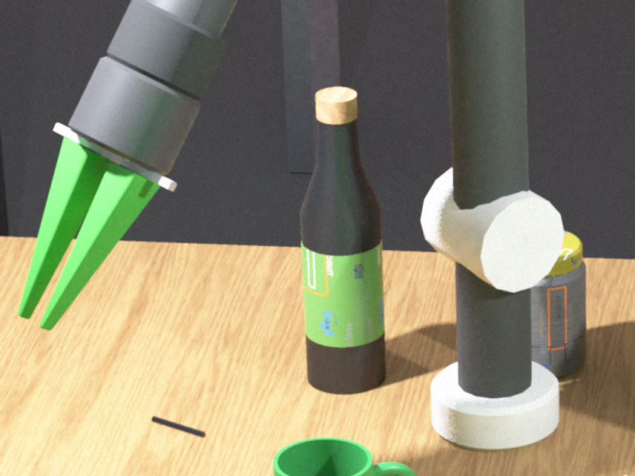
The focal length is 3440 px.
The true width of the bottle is 0.06 meters.
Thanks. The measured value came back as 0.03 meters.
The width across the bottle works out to 0.03 meters.
